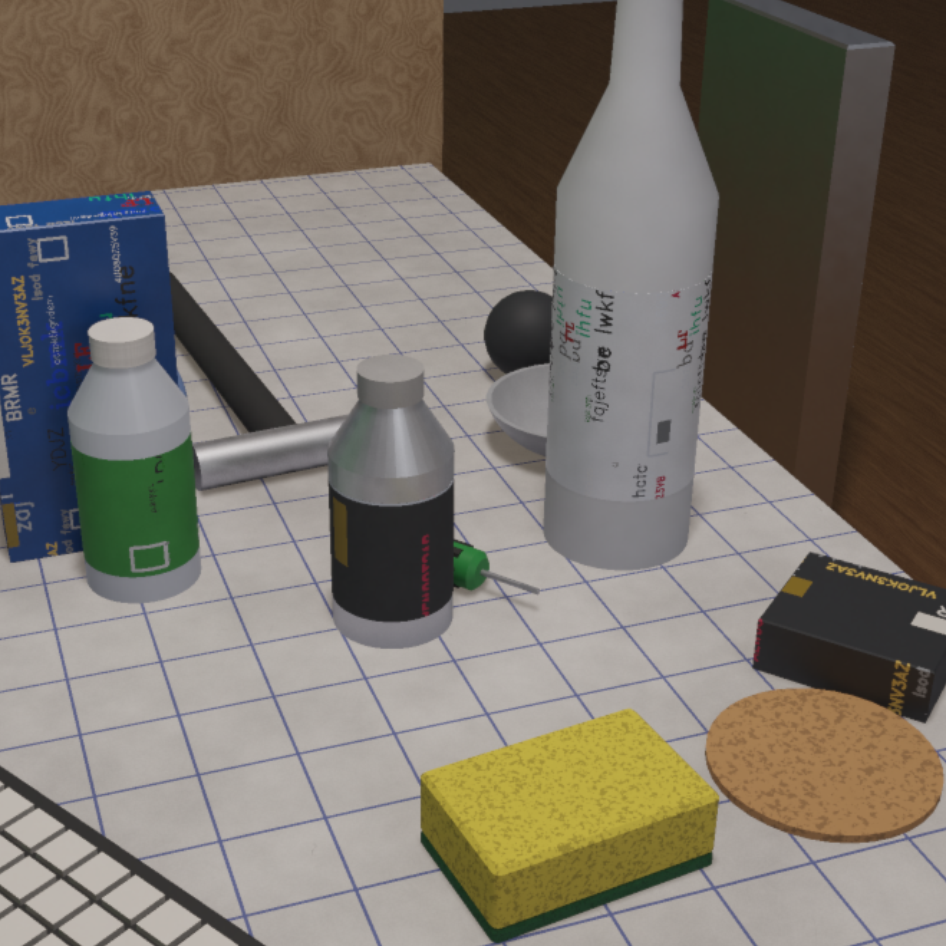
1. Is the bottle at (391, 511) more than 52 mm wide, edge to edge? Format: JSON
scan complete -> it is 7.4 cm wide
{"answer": true}
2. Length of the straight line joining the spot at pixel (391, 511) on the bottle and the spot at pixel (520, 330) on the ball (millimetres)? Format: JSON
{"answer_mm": 381}
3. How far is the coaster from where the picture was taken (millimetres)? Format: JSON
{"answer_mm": 846}
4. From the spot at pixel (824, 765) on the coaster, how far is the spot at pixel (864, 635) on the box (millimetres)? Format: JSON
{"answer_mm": 93}
